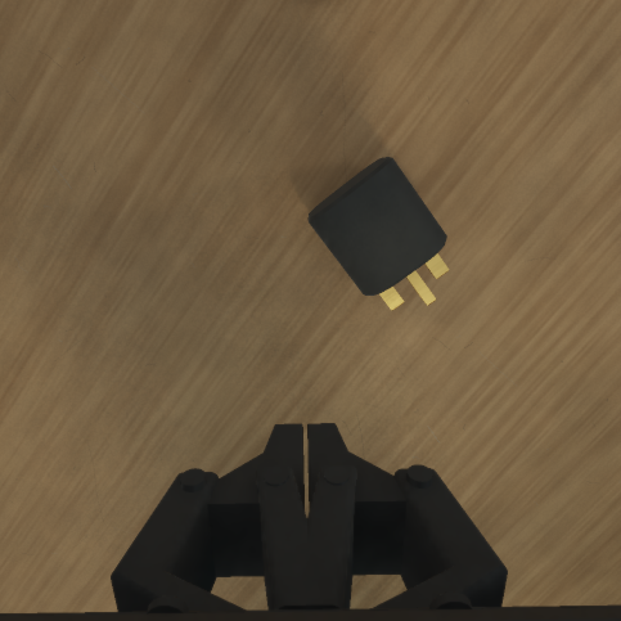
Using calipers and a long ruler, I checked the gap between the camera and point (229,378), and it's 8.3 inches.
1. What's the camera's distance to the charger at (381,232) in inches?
6.2 inches
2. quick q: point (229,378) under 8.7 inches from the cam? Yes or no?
yes
